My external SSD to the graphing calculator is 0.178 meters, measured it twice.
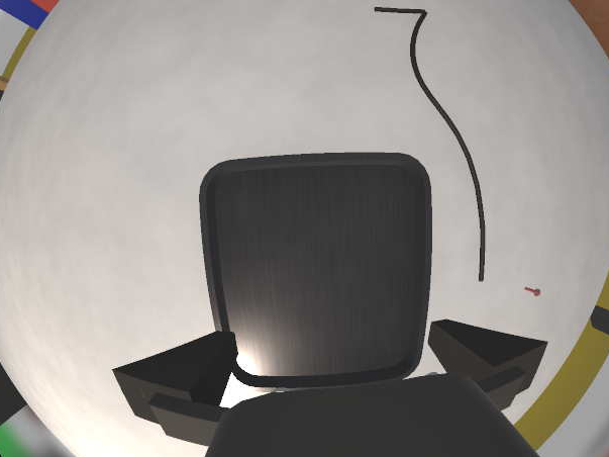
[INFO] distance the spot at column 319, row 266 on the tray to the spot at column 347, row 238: 0.024 meters.
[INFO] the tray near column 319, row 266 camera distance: 0.144 meters.
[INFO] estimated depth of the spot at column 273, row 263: 0.145 meters.
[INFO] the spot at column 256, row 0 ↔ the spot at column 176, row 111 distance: 0.114 meters.
